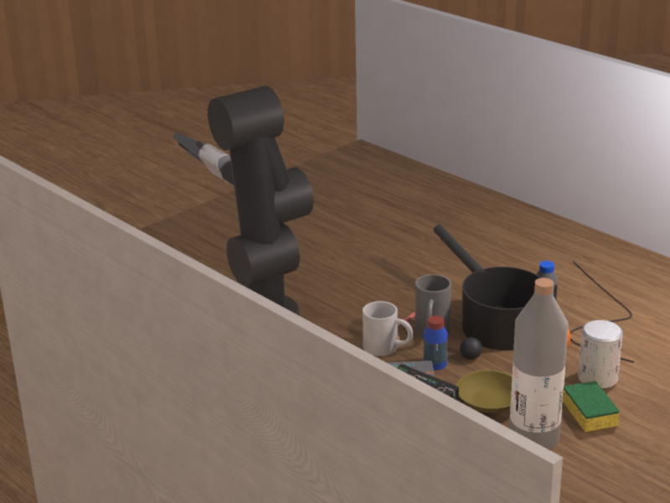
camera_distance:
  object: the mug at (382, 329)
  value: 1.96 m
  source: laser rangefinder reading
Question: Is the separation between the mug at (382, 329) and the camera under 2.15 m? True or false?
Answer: True

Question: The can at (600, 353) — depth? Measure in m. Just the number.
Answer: 1.85

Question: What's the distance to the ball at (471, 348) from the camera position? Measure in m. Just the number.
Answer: 1.95

